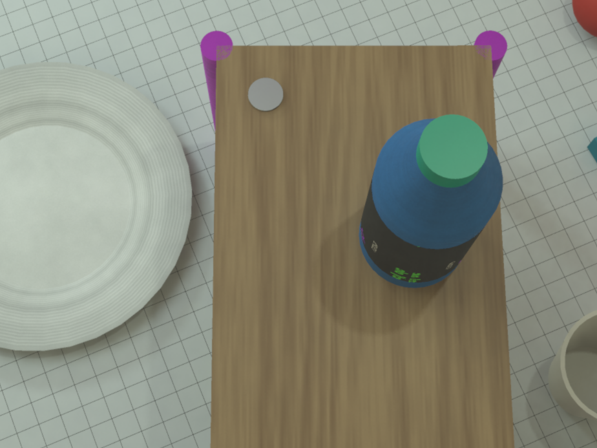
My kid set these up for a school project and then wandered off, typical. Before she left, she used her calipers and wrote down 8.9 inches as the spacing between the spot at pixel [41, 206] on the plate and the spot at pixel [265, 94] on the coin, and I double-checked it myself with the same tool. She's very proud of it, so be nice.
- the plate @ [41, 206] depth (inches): 28.2
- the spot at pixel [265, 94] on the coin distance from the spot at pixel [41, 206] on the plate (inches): 8.9
